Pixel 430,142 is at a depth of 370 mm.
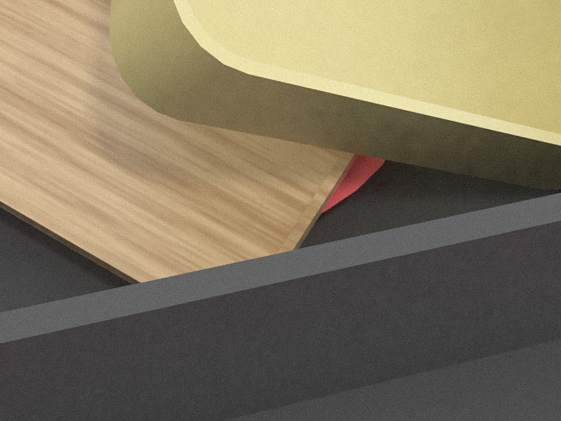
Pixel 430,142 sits 370 mm from the camera.
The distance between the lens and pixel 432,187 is 455 mm.
